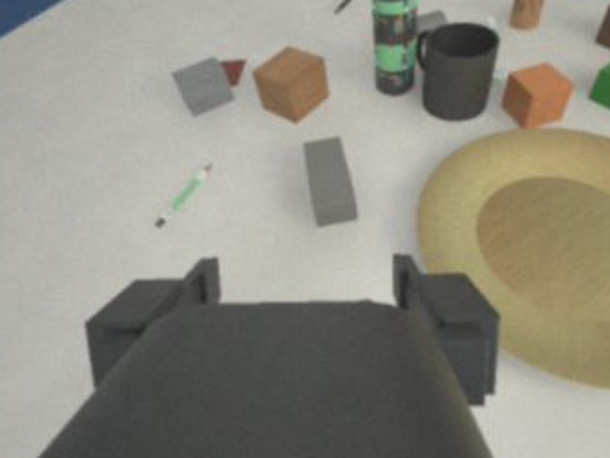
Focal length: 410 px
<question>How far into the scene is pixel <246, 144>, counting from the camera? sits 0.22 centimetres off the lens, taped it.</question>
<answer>About 51.6 centimetres, going by the photo. Is 0.22 centimetres a typo?</answer>
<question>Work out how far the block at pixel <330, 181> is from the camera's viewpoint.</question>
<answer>40.9 centimetres</answer>
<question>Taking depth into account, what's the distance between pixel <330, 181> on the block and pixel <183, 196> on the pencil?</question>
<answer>17.5 centimetres</answer>
